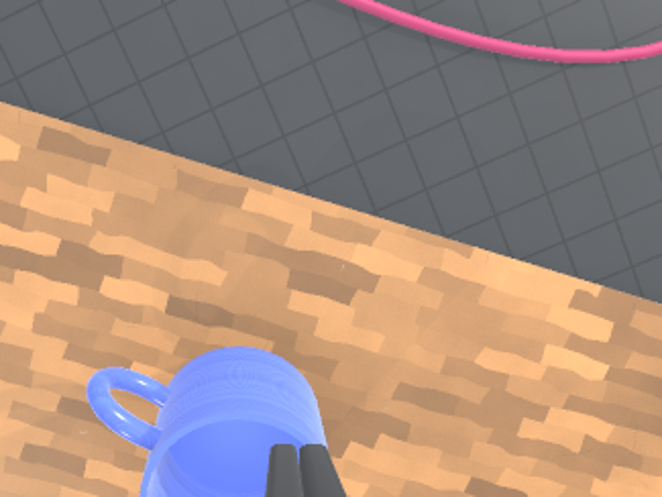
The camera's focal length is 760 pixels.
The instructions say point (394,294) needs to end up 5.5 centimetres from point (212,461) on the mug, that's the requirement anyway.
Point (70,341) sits 36.2 centimetres from the camera.
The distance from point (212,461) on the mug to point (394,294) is 12.4 centimetres.
